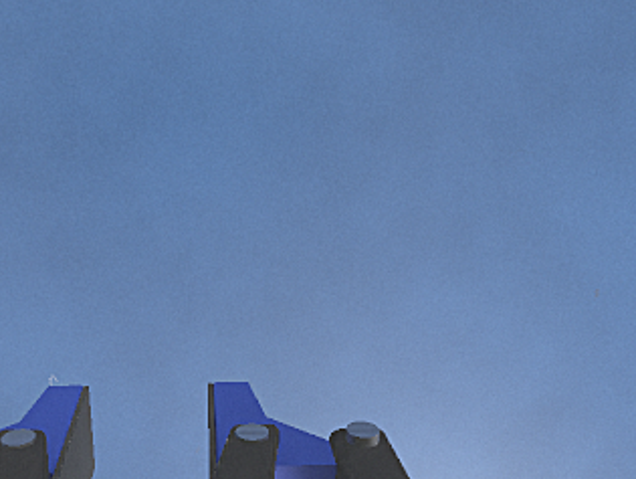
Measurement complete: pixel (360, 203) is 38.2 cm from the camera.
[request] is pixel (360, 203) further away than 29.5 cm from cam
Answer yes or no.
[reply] yes
